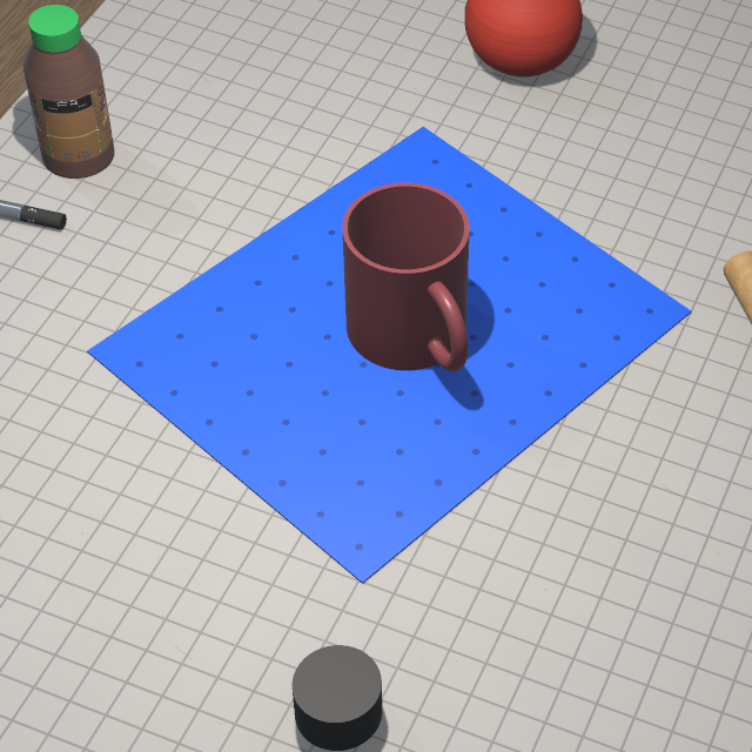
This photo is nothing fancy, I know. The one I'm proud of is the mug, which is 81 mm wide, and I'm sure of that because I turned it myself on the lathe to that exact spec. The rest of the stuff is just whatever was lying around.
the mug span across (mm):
81
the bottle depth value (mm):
1318
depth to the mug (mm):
1222
